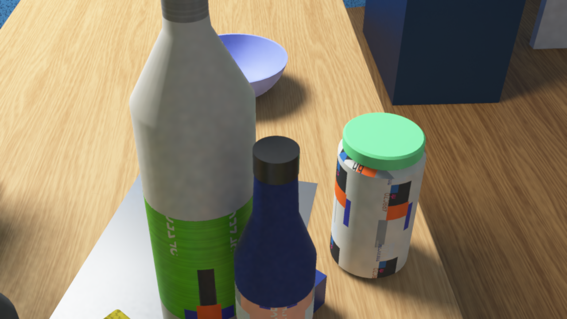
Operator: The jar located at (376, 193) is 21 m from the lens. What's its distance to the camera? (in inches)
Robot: 21 m can't be right. It looks like about 21.1in.
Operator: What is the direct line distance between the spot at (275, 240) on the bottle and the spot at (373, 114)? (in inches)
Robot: Approximately 8.3in
